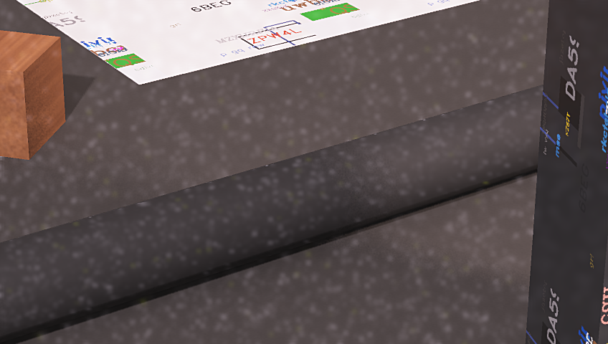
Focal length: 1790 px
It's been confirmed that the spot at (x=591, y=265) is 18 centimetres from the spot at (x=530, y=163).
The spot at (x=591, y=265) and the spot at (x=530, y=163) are 18 centimetres apart.
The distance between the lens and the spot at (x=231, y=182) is 56 centimetres.
